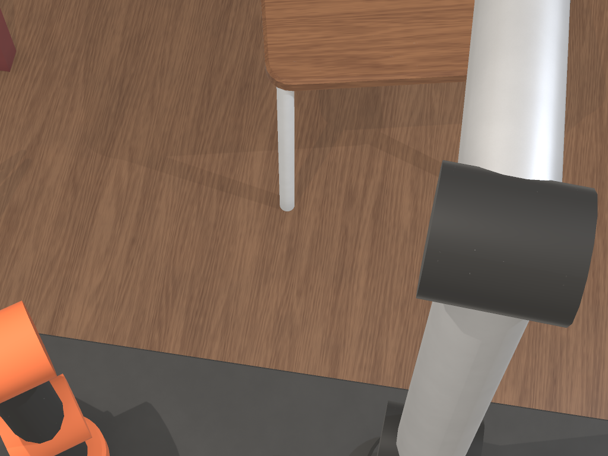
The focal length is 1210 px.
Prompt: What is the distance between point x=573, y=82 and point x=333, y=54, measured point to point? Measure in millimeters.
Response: about 714 mm

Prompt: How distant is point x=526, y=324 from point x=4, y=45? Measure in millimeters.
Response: about 1707 mm

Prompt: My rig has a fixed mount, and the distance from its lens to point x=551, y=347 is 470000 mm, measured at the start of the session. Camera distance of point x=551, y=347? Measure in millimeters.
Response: That 470000 mm doesn't fit this picture. I'd estimate 2164 mm.

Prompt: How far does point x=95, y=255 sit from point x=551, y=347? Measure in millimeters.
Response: about 845 mm

